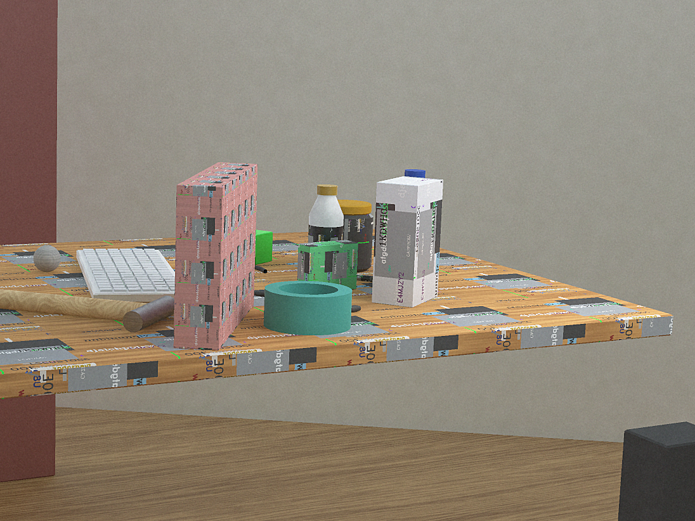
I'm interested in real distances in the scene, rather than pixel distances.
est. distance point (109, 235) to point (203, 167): 38 centimetres
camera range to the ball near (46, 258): 213 centimetres
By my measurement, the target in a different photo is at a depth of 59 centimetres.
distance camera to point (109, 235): 457 centimetres
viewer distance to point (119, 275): 207 centimetres
